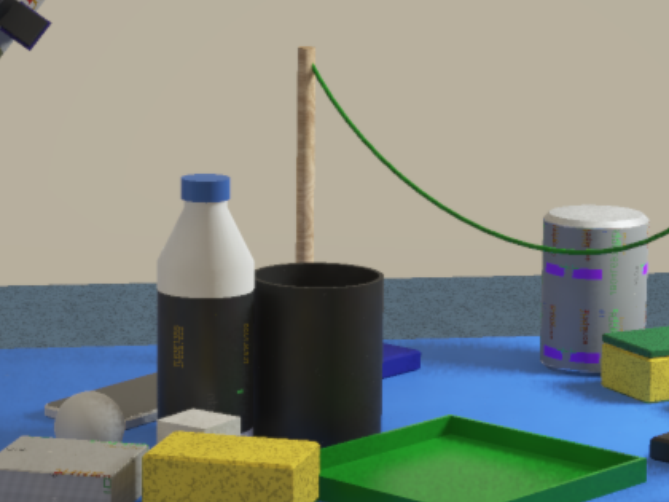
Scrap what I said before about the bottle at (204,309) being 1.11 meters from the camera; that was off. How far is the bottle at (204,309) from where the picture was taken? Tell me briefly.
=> I'd estimate 1.73 meters.
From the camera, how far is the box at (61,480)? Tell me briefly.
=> Depth: 1.61 meters.
